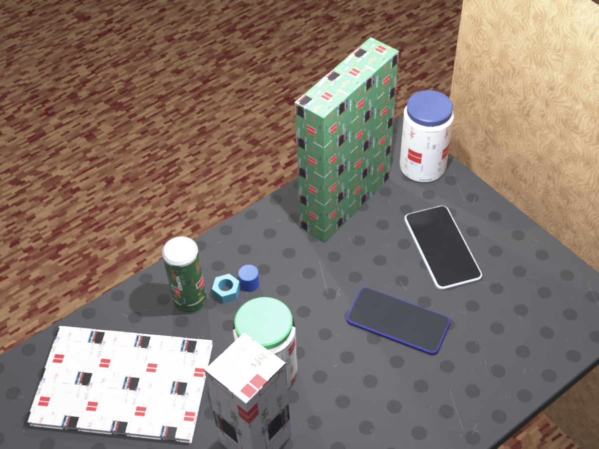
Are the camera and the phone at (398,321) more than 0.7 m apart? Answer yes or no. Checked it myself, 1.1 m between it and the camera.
yes

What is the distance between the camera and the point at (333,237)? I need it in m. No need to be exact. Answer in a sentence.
In camera coordinates, the point at (333,237) has a depth of 1.2 m.

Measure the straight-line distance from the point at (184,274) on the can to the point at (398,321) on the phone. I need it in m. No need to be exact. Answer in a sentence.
Measured point to point, the point at (184,274) on the can and the point at (398,321) on the phone are 0.3 m apart.

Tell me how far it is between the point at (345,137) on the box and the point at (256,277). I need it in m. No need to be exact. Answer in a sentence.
A straight line from the point at (345,137) on the box to the point at (256,277) would be 0.2 m long.

